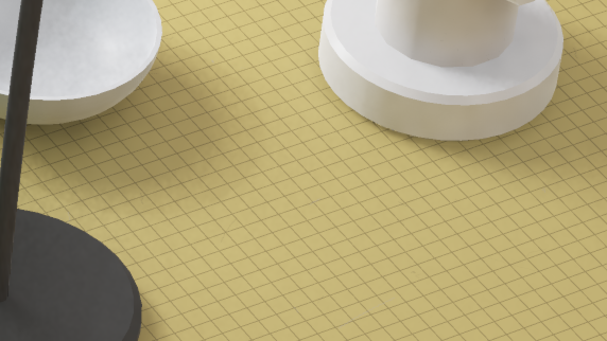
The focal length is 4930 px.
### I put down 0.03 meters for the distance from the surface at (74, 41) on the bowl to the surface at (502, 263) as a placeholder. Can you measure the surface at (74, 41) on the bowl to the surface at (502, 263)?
~0.3 meters

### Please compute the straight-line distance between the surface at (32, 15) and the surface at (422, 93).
~0.36 meters

